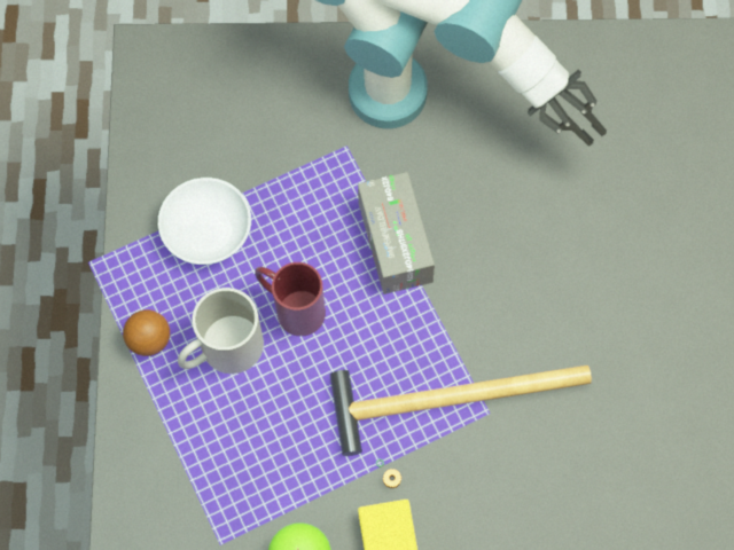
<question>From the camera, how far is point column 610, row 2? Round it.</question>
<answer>~331 centimetres</answer>
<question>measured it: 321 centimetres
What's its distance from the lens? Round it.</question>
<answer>321 centimetres</answer>
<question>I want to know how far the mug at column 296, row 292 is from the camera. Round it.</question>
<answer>~211 centimetres</answer>
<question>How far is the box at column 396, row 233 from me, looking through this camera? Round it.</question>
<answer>~207 centimetres</answer>
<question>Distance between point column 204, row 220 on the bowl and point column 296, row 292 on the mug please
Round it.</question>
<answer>~16 centimetres</answer>
